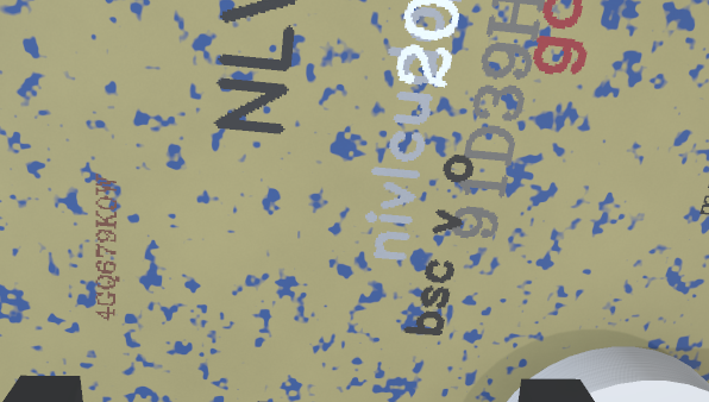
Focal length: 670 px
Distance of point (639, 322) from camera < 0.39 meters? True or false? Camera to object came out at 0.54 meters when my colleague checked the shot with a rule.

False.

